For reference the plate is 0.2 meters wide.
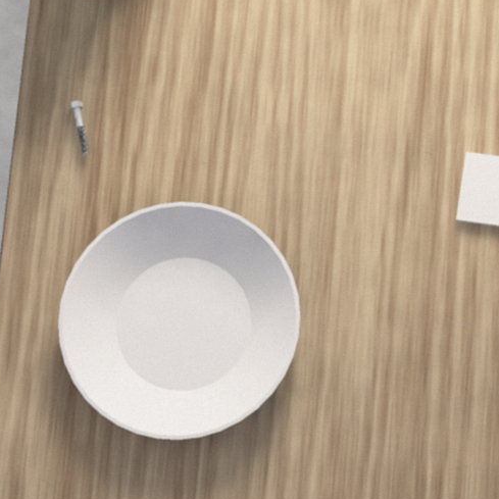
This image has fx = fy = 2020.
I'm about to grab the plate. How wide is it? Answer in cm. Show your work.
True size = 20.0 cm, as given
No estimate is needed, so the answer is 20.0 cm.
